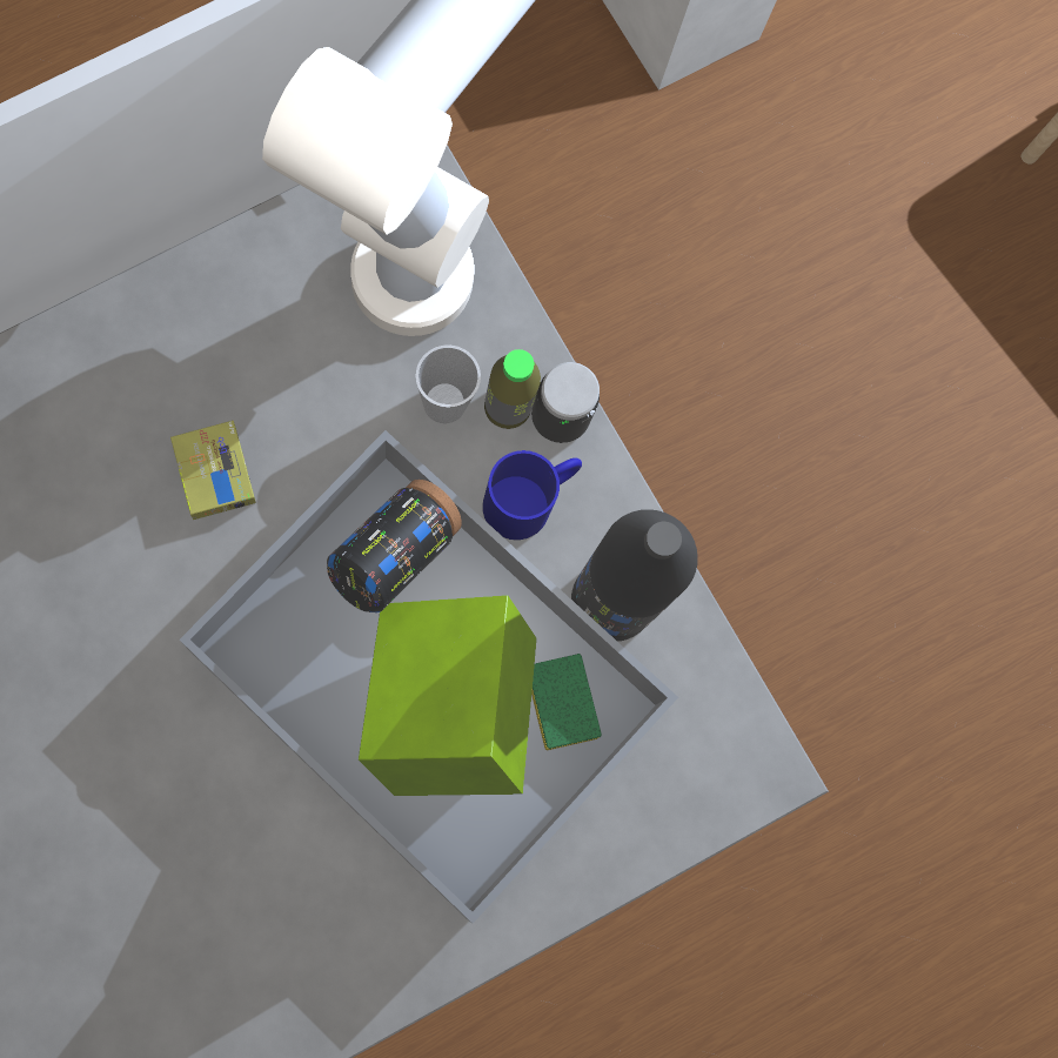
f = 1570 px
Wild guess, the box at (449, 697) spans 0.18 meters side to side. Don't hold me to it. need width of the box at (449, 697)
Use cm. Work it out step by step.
Depth ≈ 151.8 cm
Endpoints: (369, 687), (530, 702)
Apparent size = √((530 - 369)² + (702 - 687)²) = 162 px
Physical size = depth · apparent size / focal length = 151.8 · 162 / 1570 = 15.7 cm
